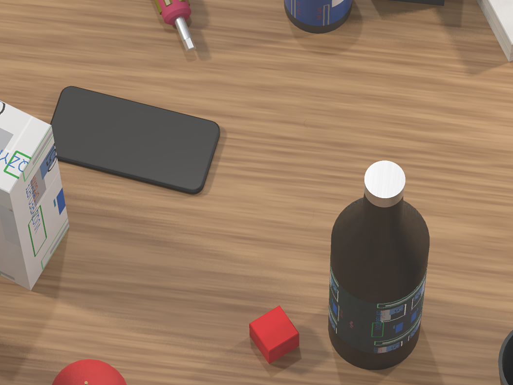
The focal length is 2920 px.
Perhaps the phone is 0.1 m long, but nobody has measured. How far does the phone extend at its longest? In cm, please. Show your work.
Distance ≈ 246.9 cm
Opposite edges: (52, 119), (211, 160)
Size in the image = sqrt((211 - 52)^2 + (160 - 119)^2) = 164 px
Real size = distance * size in the image / focal length = 246.9 * 164 / 2920 = 13.9 cm
